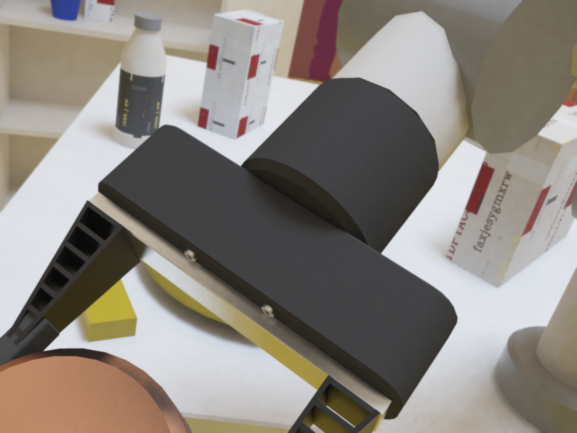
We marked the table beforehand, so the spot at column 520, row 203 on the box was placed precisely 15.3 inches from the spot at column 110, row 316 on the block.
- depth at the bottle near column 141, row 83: 27.5 inches
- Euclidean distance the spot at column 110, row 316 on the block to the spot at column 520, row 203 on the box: 15.3 inches
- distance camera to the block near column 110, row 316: 17.1 inches
